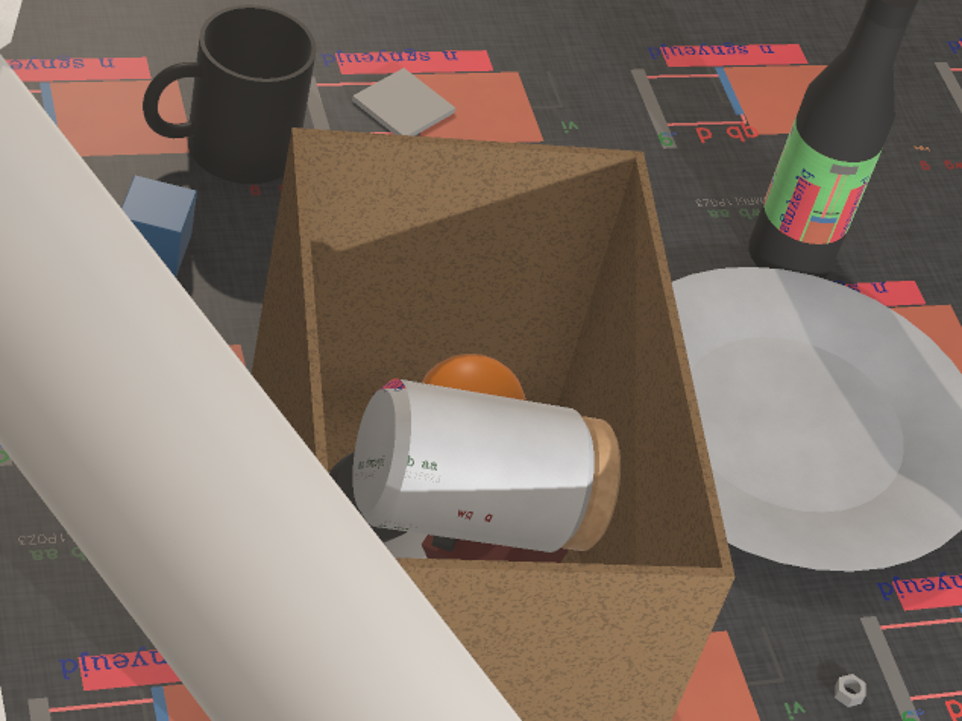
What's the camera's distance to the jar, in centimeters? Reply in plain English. The jar sits about 115.4 centimeters away.
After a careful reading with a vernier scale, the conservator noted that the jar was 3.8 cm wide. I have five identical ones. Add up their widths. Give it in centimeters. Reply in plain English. Going by the figure you gave, it's 19 centimeters.
